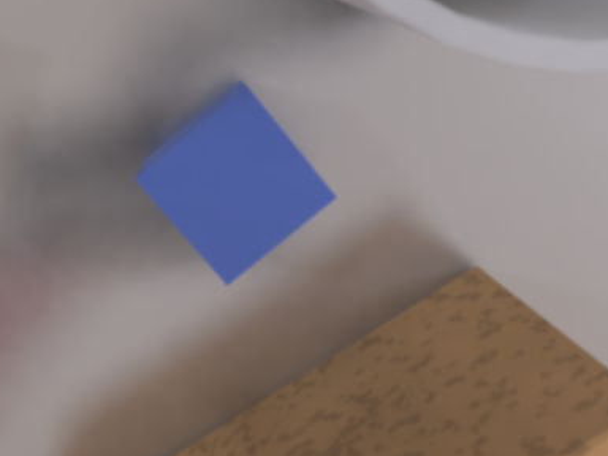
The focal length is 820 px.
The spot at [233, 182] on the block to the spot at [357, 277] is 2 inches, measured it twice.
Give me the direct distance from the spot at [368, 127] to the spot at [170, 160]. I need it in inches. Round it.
2
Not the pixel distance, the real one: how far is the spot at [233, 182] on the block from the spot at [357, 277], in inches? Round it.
2
